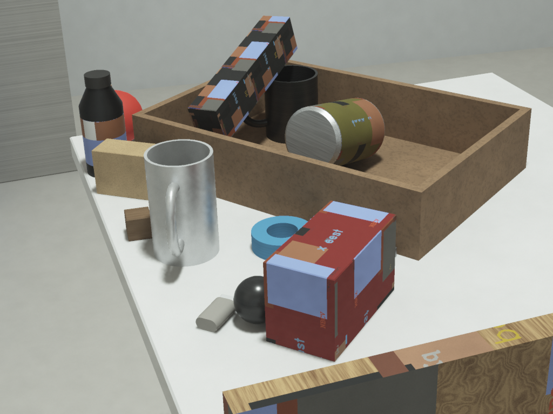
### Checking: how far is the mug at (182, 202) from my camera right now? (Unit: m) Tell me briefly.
It's 0.901 m away.

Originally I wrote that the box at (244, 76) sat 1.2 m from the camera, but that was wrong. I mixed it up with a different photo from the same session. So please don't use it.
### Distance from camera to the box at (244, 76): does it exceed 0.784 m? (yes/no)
yes

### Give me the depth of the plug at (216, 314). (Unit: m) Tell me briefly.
I'd say 0.832 m.

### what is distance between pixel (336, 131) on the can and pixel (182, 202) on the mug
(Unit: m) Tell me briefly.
~0.216 m

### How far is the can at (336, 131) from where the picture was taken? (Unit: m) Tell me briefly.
Looks like 1.03 m.

